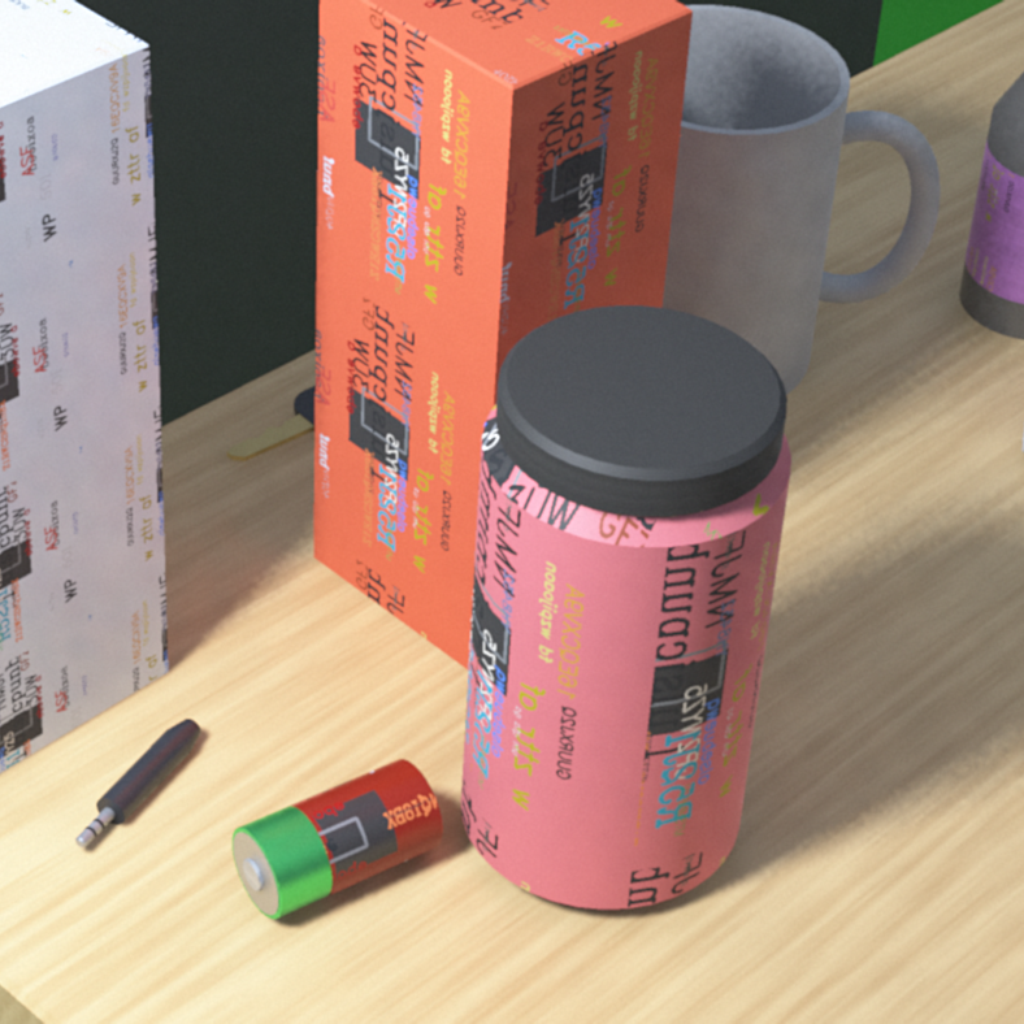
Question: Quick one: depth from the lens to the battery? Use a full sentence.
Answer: The distance between the lens and the battery is 74.2 centimeters.

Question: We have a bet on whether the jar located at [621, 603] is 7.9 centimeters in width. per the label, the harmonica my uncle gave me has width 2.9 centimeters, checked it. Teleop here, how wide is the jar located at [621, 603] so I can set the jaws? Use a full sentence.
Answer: Width-wise, the jar located at [621, 603] comes in at 7.5 centimeters.

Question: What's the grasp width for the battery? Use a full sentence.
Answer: The width of the battery is 2.5 centimeters.

